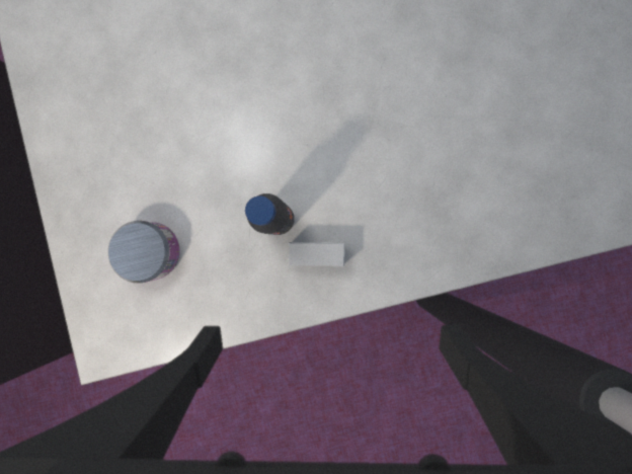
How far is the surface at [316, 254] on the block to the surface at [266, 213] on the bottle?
approx. 107 mm

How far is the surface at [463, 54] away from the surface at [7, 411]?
approx. 1830 mm

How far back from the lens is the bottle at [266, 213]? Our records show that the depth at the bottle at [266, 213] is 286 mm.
286 mm

